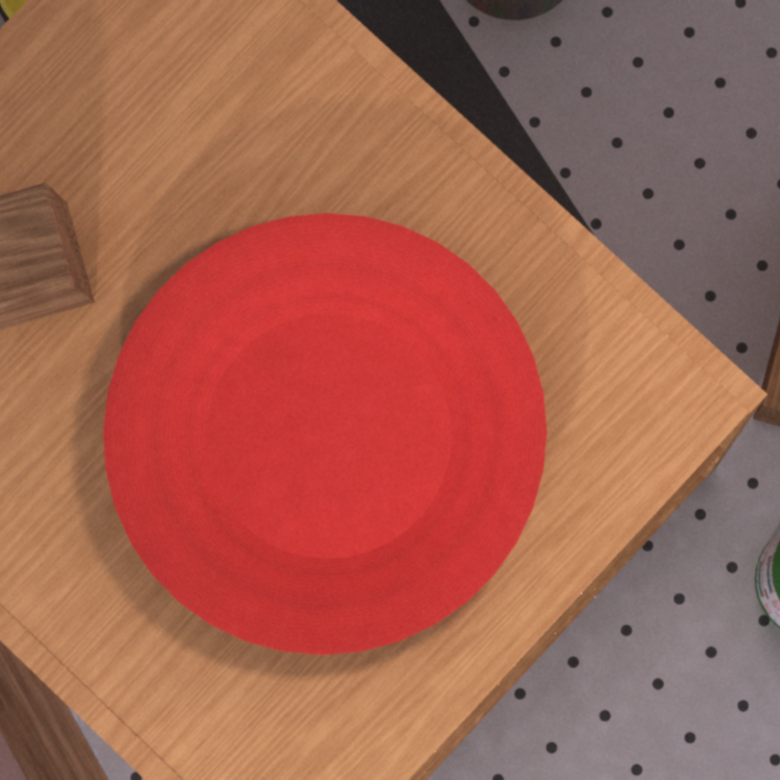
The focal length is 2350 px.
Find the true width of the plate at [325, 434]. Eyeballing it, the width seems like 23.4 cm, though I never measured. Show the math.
Depth: about 89.1 cm
Edge pixels: (168, 590), (481, 277)
Size in pixels = sqrt((481 - 168)^2 + (590 - 277)^2) = 443 px
Real size = depth * size in pixels / focal length = 89.1 * 443 / 2350 = 16.8 cm
